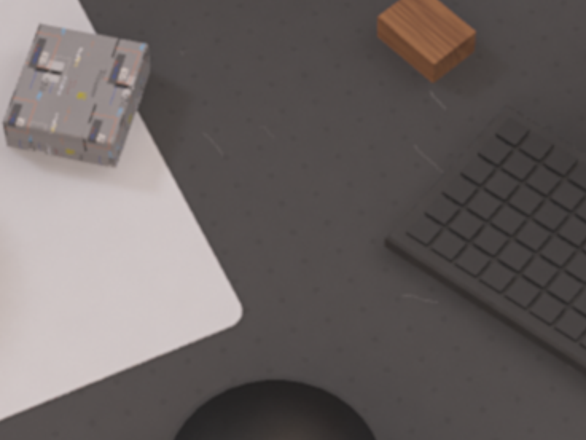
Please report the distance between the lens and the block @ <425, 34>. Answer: 1.85 m
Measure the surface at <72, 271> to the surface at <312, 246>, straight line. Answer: 0.15 m
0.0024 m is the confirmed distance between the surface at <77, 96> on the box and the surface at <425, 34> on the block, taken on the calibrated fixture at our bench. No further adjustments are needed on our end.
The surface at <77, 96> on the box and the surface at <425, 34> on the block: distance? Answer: I think there's been a mix-up: it looks like 0.23 m, not 0.0024 m.
